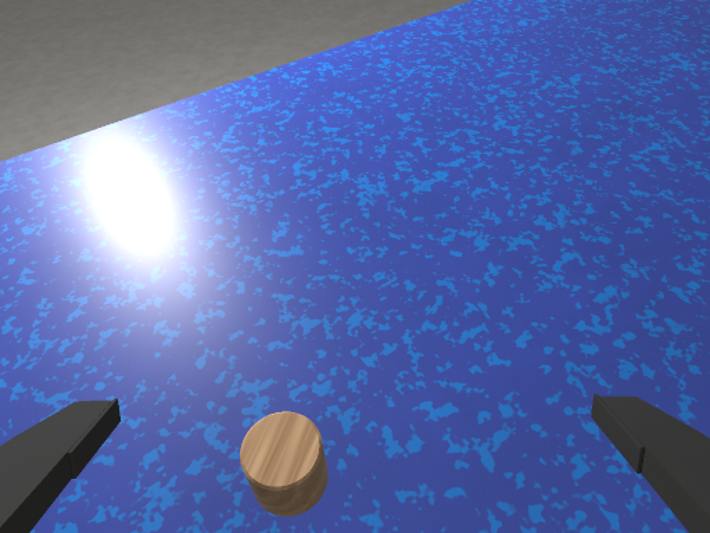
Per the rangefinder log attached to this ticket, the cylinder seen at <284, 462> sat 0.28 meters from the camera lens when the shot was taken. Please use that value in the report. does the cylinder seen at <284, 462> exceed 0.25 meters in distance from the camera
Yes.
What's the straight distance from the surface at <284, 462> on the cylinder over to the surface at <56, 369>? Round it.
0.2 meters.
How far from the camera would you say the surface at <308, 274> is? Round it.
0.43 meters.
